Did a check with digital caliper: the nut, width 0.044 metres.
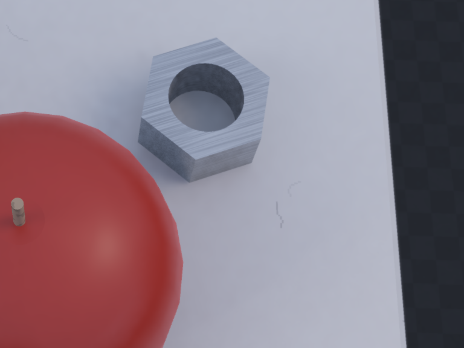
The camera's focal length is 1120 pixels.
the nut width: 0.044 metres
